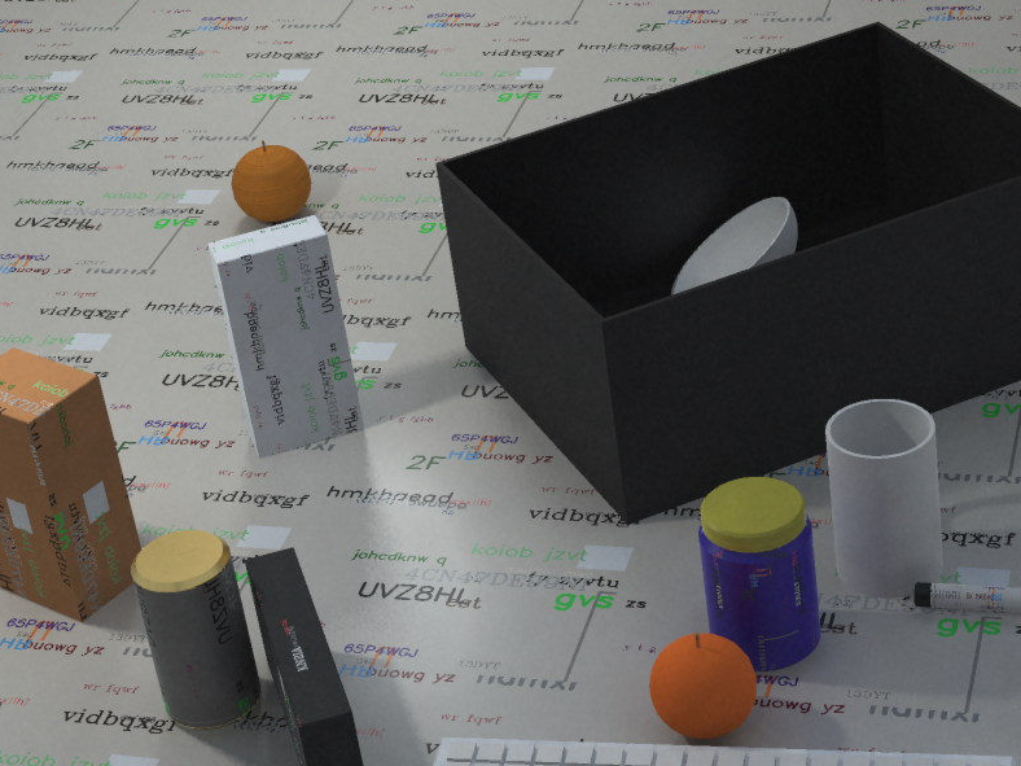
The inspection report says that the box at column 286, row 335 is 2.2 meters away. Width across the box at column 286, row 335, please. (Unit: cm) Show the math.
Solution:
Distance: about 220.0 cm (your figure)
Edge pixels: (231, 348), (344, 324)
Size in pixels = sqrt((344 - 231)^2 + (348 - 324)^2) = 116 px
Focal length: about 2510 px
True size = distance * size in pixels / focal length = 220.0 * 116 / 2510 = 10.2 cm
